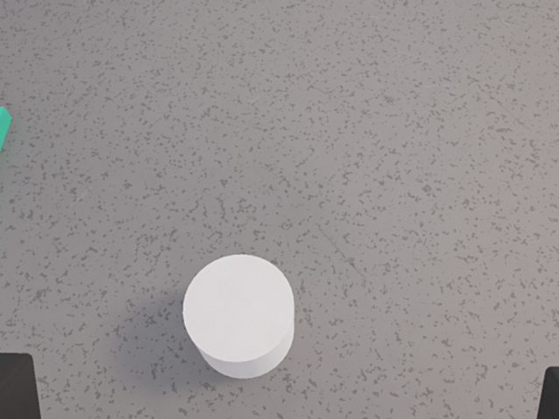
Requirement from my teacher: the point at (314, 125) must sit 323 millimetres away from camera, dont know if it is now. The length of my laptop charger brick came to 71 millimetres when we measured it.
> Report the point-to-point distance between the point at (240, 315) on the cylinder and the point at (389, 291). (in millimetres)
52
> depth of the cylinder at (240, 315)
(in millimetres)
141
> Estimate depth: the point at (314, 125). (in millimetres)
198
